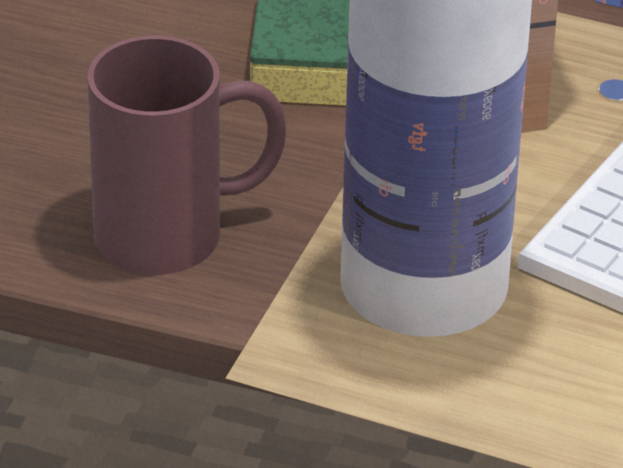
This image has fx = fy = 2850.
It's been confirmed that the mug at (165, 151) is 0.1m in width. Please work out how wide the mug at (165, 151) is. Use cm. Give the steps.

Physical size = 10.0 cm (as stated)
Answer: 10.0 cm
